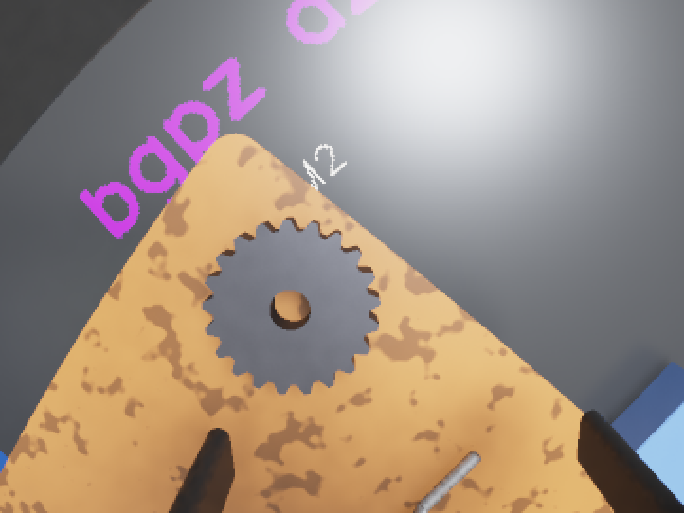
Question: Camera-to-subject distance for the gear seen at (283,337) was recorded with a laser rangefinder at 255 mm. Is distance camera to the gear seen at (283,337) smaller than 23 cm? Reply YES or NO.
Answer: NO

